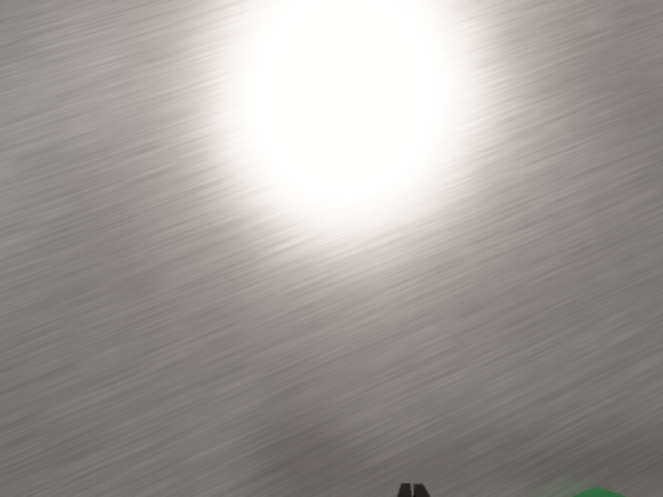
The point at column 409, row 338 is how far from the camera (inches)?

12.9 in

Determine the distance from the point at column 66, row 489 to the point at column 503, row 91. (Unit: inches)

13 in

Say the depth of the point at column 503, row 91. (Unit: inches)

14.4 in

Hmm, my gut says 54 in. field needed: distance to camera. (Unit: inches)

14.4 in

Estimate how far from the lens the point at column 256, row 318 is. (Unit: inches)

12.8 in

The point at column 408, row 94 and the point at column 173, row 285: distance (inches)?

7 in

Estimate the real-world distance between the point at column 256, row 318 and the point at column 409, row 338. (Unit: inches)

3.3 in

